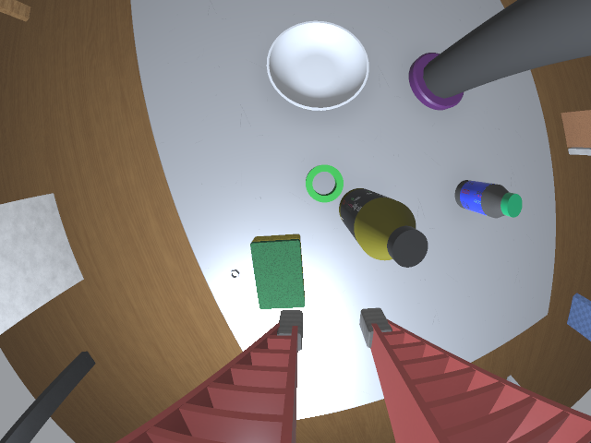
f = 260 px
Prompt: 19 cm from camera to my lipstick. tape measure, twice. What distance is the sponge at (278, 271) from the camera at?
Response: Looks like 34.7 cm.

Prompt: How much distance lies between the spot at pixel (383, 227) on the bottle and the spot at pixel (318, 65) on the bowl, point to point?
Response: Just about 24.9 cm.

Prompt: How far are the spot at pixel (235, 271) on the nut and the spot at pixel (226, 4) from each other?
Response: Around 42.1 cm, point to point.

